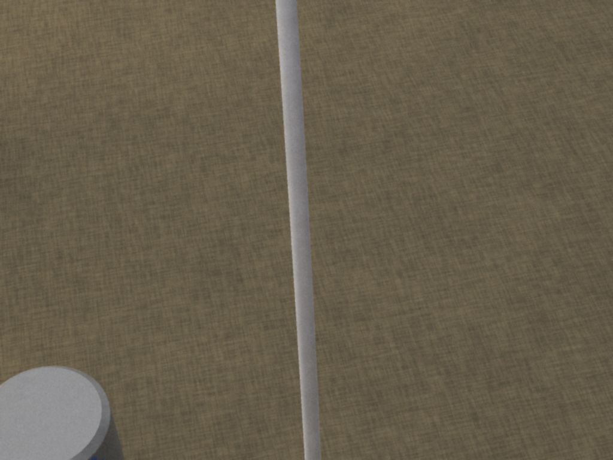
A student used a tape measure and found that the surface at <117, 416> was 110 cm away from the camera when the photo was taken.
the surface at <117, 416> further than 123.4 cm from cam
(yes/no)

no

